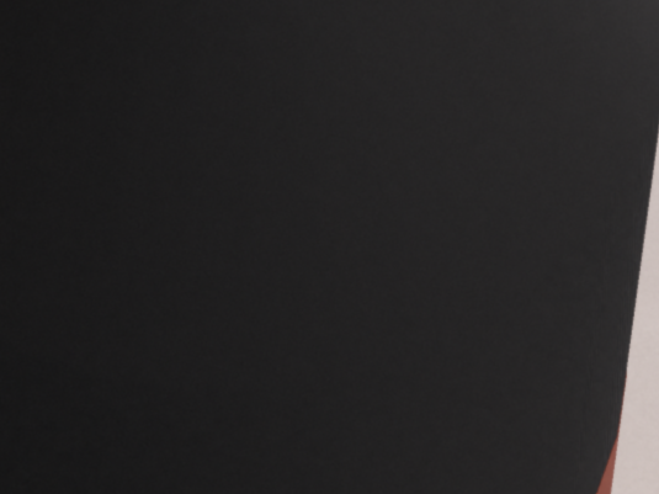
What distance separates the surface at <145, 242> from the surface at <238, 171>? 1.2 cm
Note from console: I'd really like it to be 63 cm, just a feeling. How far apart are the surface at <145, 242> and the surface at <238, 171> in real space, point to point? 1.2 cm
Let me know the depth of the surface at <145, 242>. 37.2 cm
